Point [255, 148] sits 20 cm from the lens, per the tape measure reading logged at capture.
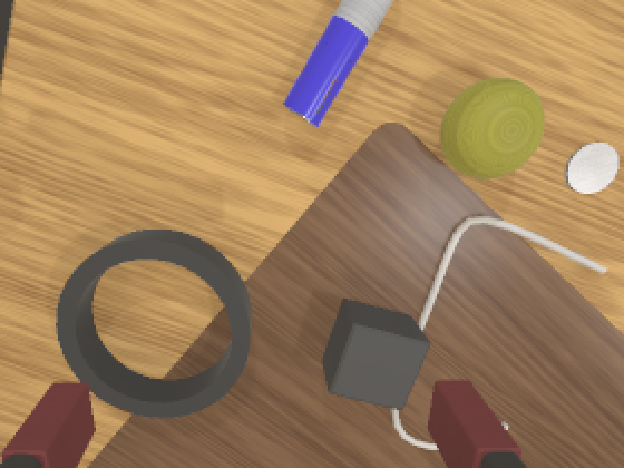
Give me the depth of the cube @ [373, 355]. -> 18.8 cm.
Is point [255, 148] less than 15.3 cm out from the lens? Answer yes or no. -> No.
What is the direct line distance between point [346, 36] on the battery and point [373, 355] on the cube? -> 11.5 cm.
